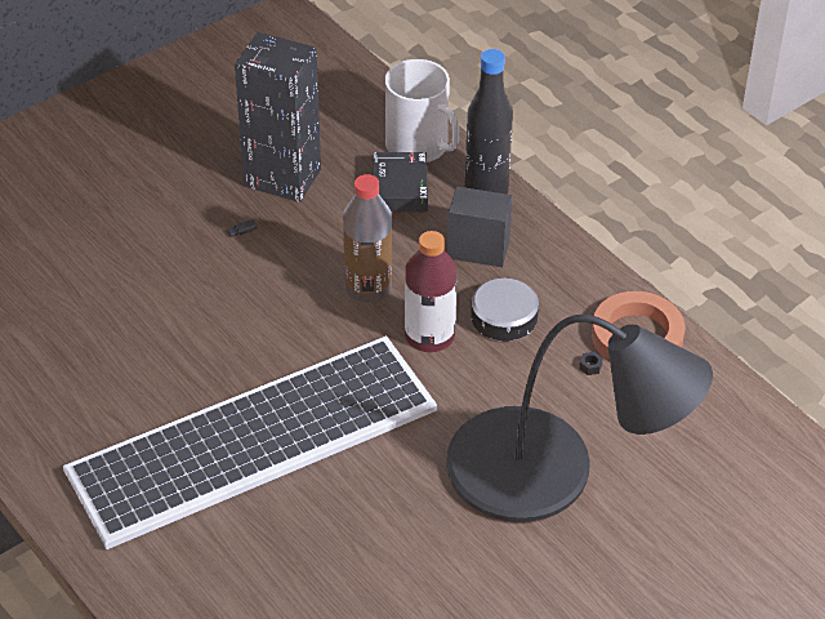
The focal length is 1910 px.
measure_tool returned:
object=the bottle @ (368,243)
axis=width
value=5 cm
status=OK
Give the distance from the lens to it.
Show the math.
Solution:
Physical size = 5.0 cm (given)
Opposite edges: (344, 239), (391, 239)
Size in pixels = 391 − 344 = 47 px
Depth = focal length × physical size / size in pixels = 1910 × 5.0 / 47 = 203.2 cm
